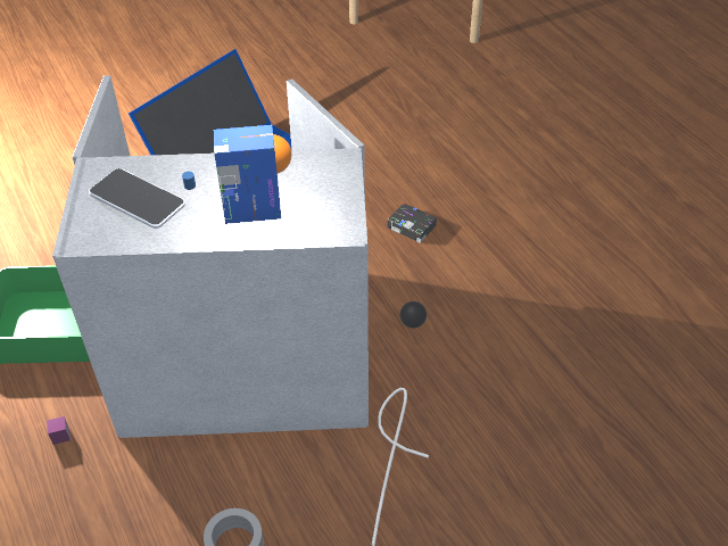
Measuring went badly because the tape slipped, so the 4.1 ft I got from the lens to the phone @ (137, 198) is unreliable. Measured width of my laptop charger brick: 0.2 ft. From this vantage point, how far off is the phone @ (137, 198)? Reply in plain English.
The phone @ (137, 198) sits about 5.2 ft away.

